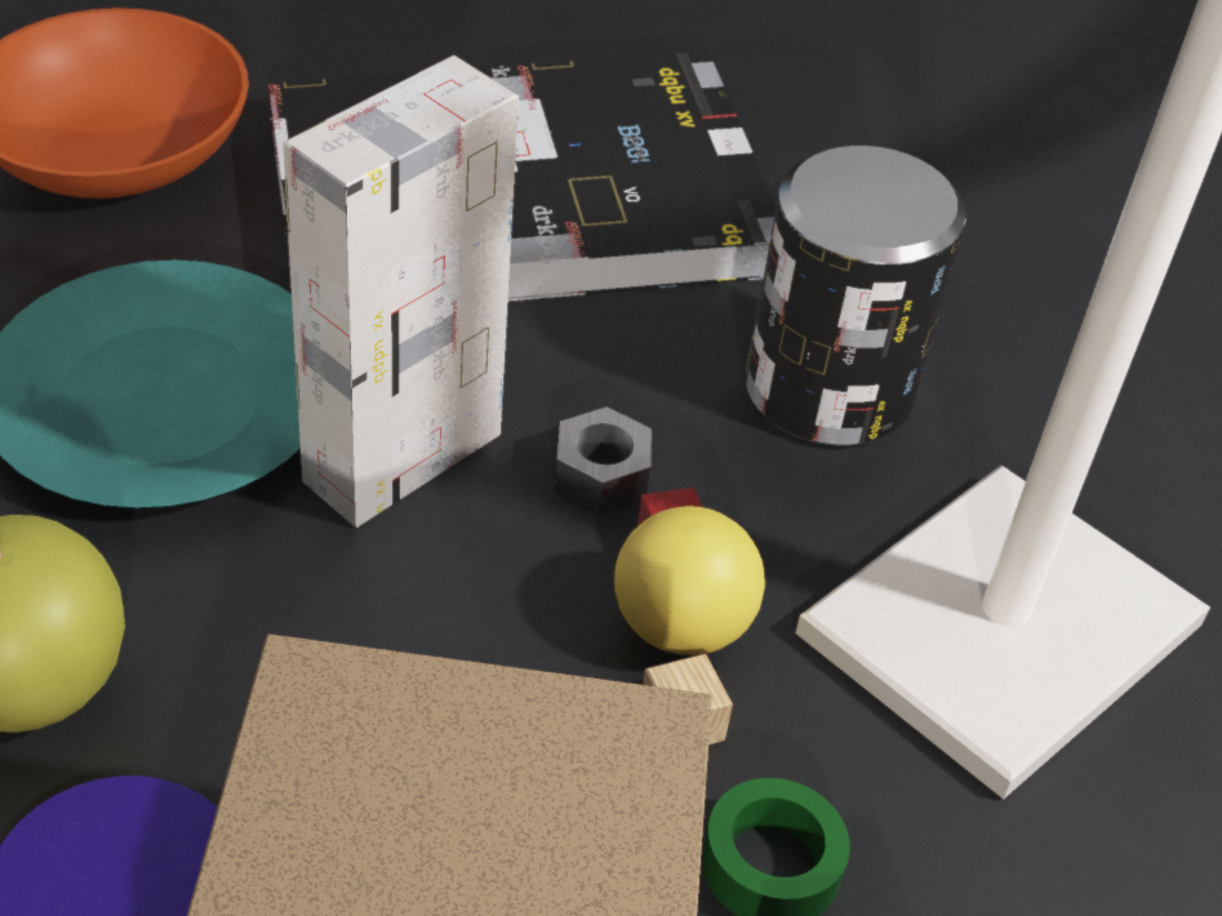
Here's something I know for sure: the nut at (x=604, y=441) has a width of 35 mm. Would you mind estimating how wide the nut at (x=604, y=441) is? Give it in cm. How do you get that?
Physical size = 3.5 cm (from the question)
No estimate is needed, so the answer is 3.5 cm.
